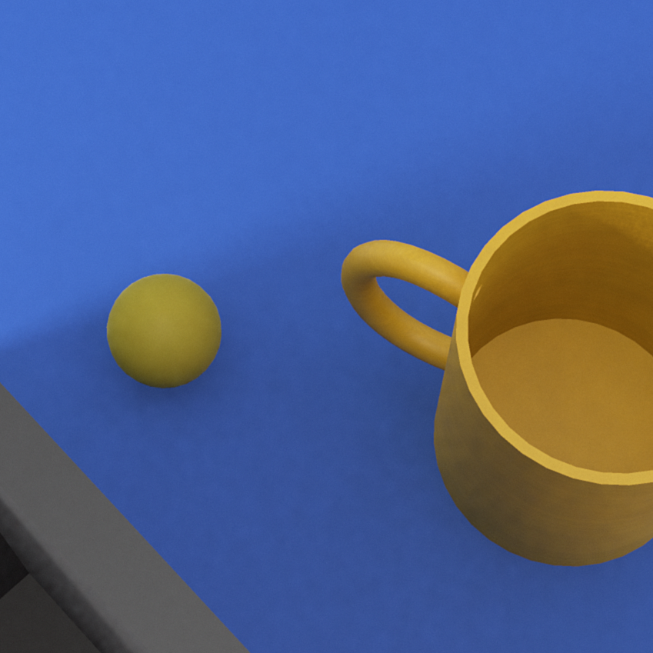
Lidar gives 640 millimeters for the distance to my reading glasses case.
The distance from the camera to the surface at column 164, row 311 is 516 millimeters.
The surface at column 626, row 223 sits 476 millimeters from the camera.
